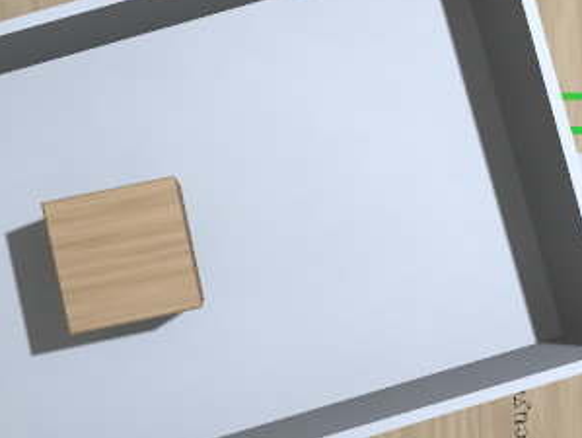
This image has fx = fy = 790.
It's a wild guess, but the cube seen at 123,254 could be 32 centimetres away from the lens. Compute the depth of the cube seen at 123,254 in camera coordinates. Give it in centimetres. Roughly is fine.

30 centimetres.

